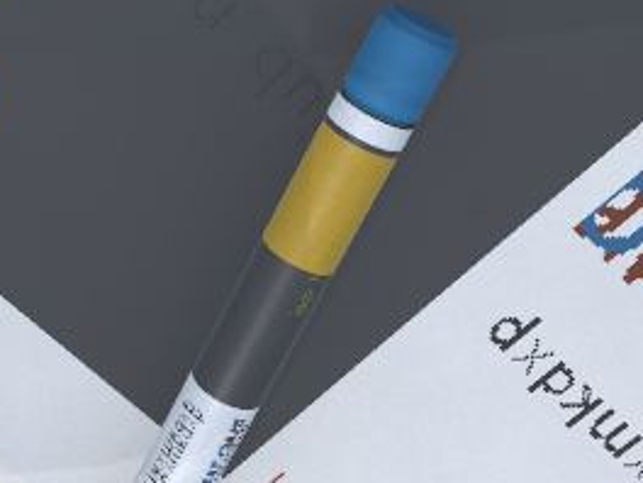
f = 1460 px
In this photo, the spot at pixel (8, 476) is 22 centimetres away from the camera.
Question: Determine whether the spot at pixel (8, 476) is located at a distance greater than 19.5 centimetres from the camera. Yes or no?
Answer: yes

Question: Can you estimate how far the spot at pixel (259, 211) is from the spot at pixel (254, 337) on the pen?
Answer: approx. 1.8 centimetres

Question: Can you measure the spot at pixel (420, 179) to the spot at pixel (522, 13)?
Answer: approx. 2.6 centimetres

